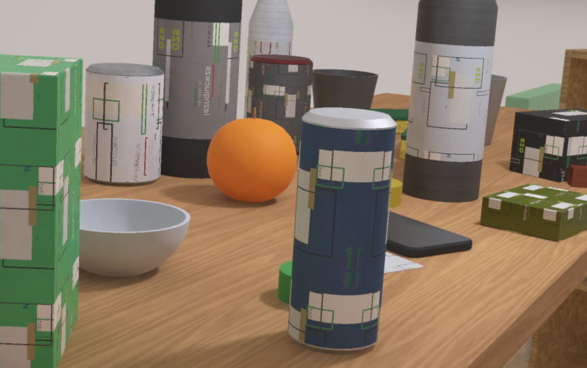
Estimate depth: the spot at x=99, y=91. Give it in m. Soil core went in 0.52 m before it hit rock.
0.96 m.
